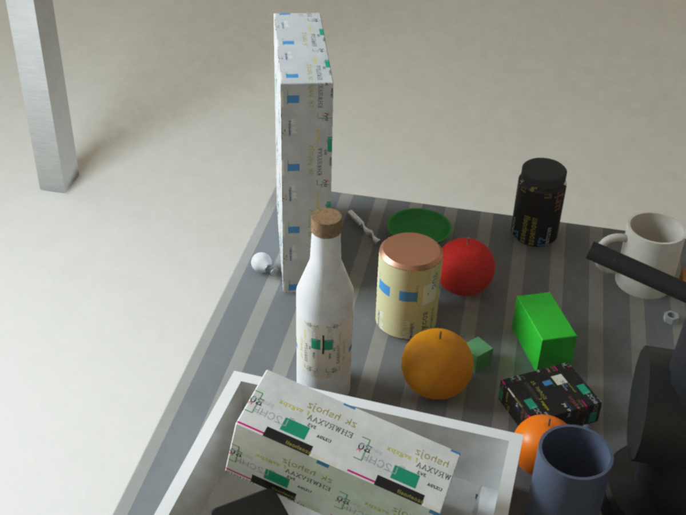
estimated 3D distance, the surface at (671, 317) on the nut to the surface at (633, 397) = 0.313 m.
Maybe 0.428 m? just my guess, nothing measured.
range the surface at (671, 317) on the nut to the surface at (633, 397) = 0.313 m.
